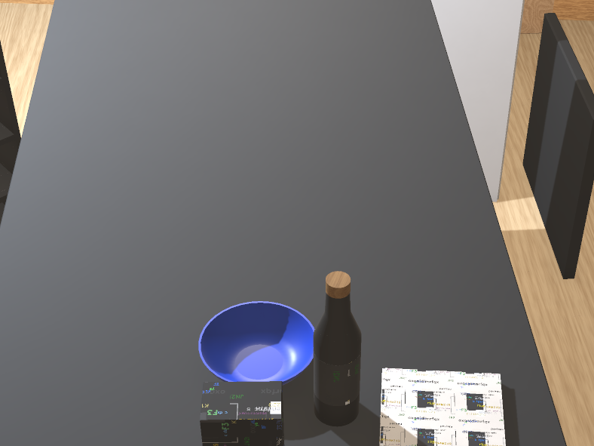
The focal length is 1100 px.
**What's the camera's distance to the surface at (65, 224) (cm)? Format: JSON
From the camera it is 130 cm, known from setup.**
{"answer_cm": 130}

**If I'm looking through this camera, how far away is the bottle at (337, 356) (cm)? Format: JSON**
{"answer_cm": 99}

